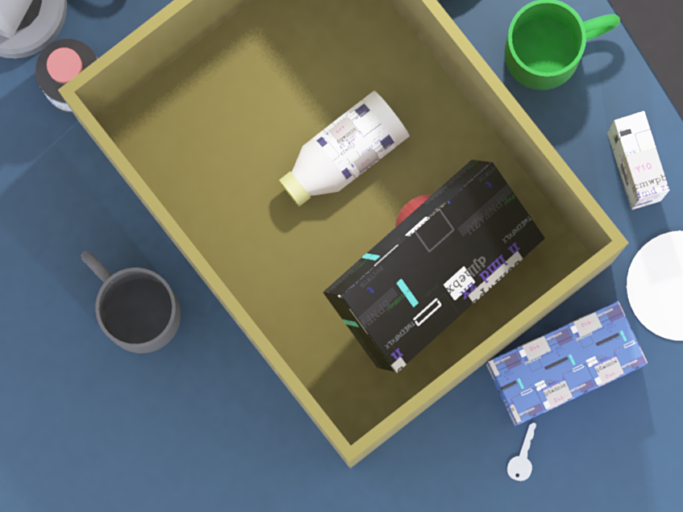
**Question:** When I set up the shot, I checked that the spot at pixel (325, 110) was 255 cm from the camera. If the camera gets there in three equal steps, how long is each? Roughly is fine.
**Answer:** 85 cm

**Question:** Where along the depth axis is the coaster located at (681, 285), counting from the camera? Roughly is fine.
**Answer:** approx. 254 cm

